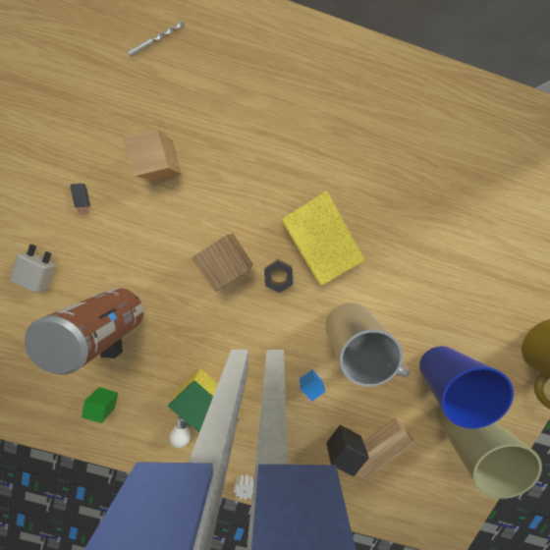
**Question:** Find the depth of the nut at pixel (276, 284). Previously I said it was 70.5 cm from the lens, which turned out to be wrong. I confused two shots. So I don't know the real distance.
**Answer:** 35.9 cm

